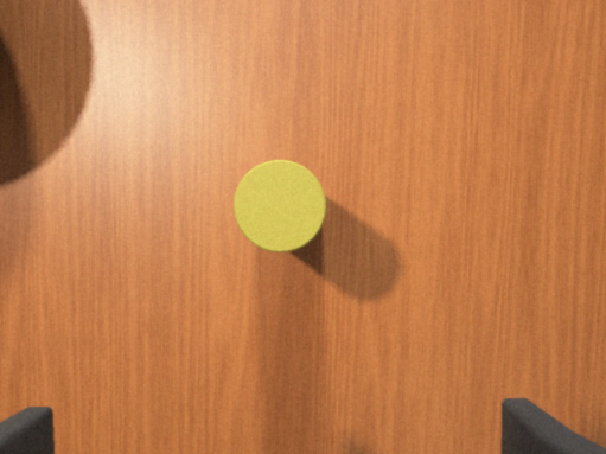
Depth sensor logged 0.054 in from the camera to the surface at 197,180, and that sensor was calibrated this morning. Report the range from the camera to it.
That 0.054 in doesn't fit this picture. I'd estimate 10.3 in.

